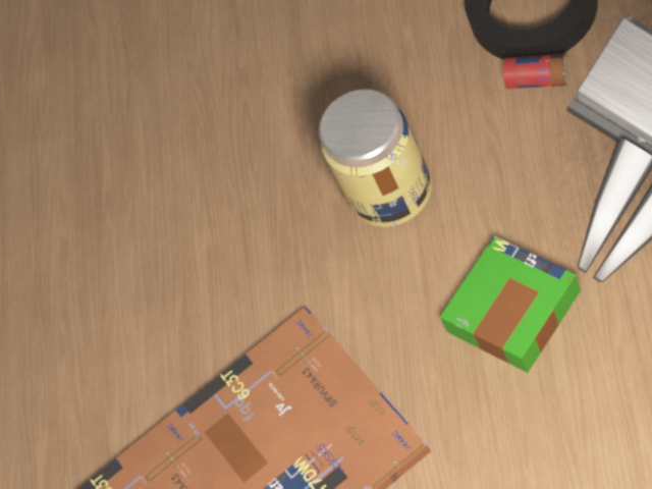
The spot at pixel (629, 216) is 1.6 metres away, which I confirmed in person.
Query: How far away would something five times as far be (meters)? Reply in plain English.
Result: That comes to 8 metres.
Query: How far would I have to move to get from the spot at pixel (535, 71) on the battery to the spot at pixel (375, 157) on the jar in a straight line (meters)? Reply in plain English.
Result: Going straight from the spot at pixel (535, 71) on the battery to the spot at pixel (375, 157) on the jar covers 0.2 metres.
